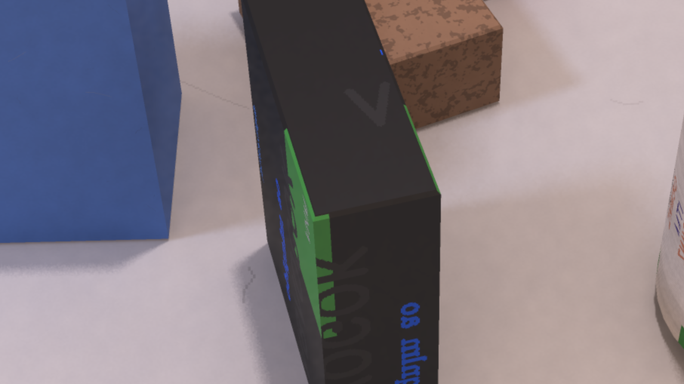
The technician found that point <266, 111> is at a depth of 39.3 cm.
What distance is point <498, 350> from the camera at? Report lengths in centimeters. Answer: ~44 centimeters
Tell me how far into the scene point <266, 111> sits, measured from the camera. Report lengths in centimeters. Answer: 39.3 centimeters
